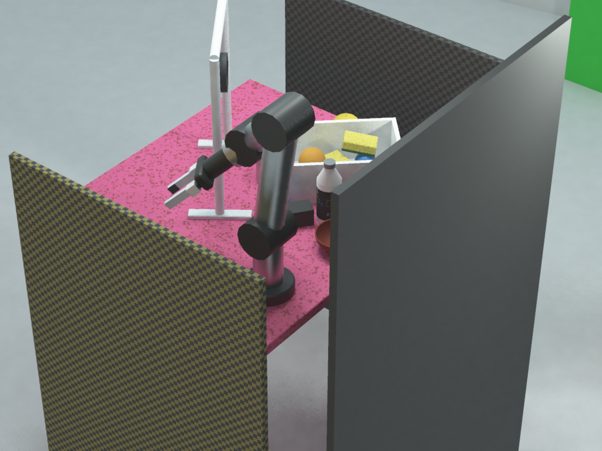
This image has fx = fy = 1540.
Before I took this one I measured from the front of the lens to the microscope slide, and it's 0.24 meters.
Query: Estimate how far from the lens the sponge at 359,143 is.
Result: 3.95 meters.
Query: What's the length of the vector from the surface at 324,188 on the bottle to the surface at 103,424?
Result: 0.89 meters.
